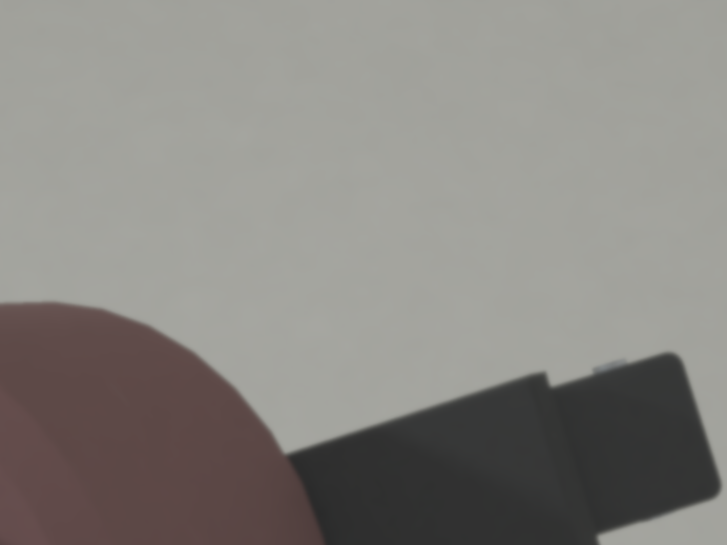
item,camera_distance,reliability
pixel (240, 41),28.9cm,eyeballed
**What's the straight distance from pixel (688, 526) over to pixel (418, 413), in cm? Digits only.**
126.4

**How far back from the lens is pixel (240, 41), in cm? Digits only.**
197.4

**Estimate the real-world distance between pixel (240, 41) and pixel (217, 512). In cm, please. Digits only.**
183.6

